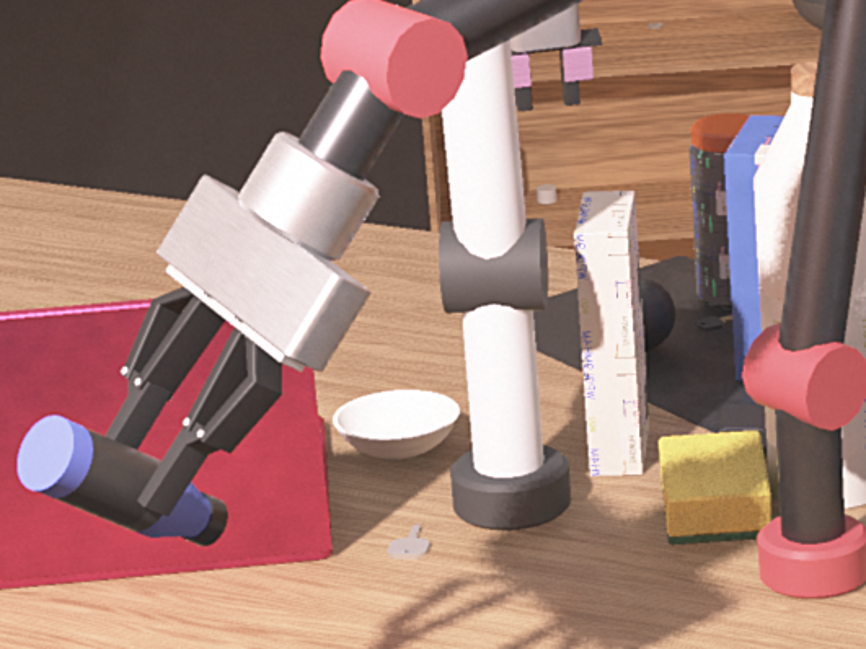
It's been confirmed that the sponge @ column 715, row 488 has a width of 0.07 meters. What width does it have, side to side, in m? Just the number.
0.07
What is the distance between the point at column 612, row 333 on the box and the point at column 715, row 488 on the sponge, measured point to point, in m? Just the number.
0.14
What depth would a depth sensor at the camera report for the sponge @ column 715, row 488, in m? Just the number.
2.68
